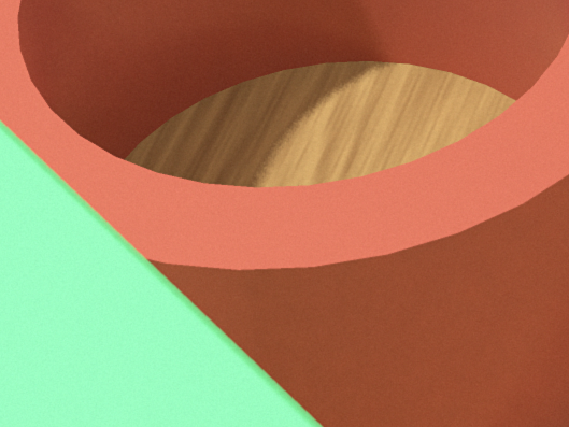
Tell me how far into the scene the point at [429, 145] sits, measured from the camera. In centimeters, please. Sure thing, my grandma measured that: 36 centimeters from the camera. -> 36 centimeters
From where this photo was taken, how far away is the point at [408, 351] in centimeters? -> ~30 centimeters
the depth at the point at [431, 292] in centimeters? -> ~29.4 centimeters
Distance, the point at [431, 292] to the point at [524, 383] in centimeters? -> ~2.3 centimeters
